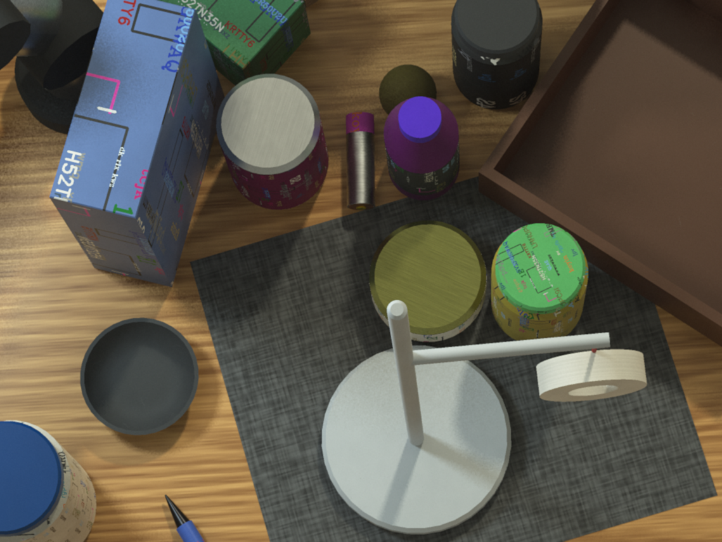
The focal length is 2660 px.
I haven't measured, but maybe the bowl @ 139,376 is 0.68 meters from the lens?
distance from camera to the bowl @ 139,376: 1.95 meters
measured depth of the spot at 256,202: 1.96 meters
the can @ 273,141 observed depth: 1.87 meters
